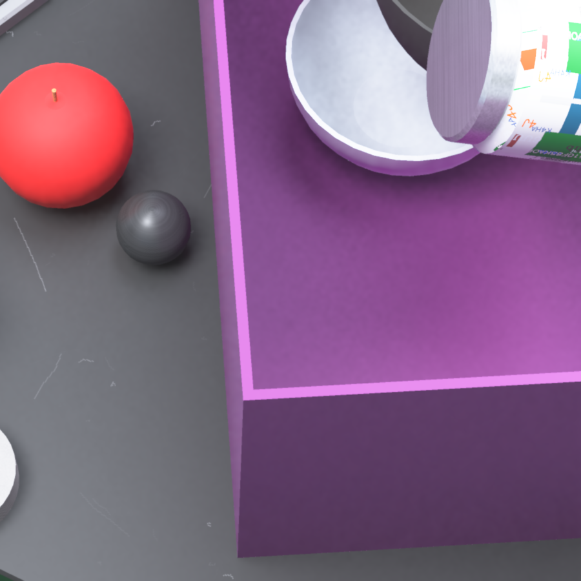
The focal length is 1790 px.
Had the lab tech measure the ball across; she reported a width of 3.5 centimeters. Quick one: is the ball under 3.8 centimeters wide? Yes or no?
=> yes
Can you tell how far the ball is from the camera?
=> 83.5 centimeters
